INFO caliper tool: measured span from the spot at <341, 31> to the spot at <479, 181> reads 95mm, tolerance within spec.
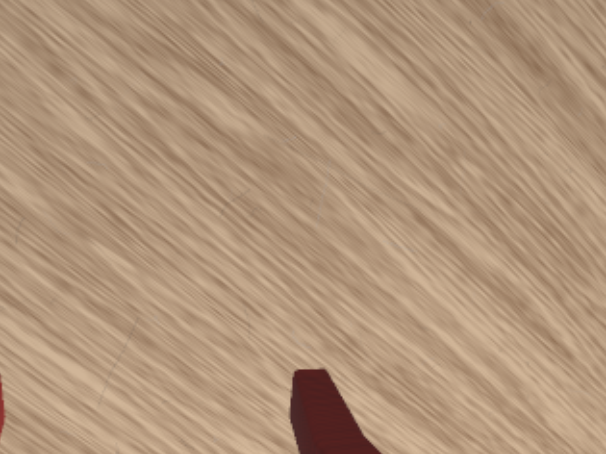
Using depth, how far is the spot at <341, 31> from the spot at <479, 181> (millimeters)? 95mm
